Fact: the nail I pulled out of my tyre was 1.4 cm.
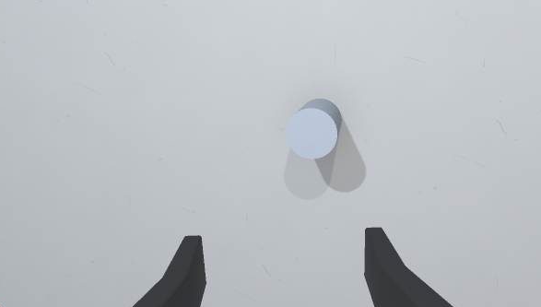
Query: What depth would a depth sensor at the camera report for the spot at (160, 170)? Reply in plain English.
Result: 48 cm or so.
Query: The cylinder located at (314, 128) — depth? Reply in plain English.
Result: I'd say 35.8 cm.
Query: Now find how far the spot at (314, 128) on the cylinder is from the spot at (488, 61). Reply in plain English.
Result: About 17.9 cm apart.
